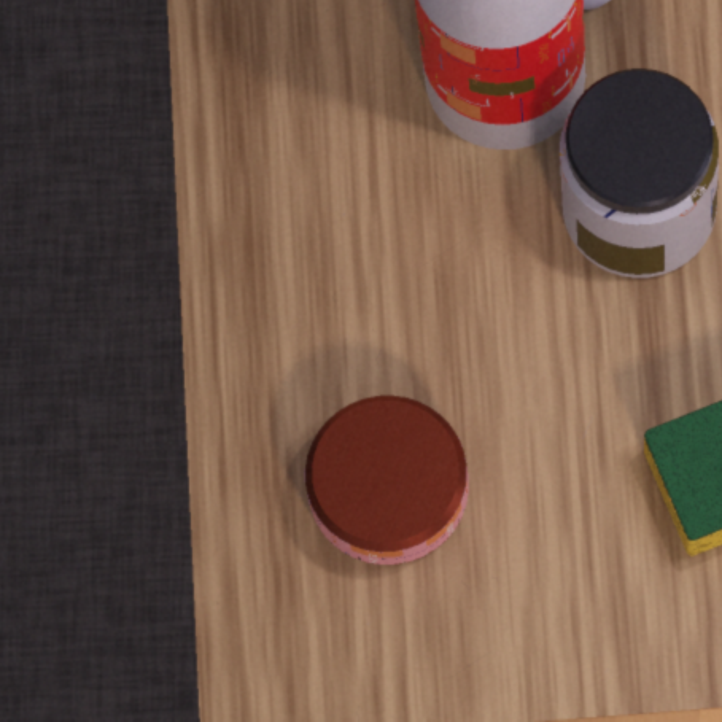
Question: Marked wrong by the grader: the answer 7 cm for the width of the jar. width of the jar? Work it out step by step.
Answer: Distance from the camera ≈ 248.2 cm
Edges: (562, 173), (718, 173)
Span in pixels = 718 − 562 = 156 px
Focal length ≈ 4780 px
Actual span = distance from the camera × span in pixels ÷ focal length = 248.2 × 156 ÷ 4780 = 8.1 cm
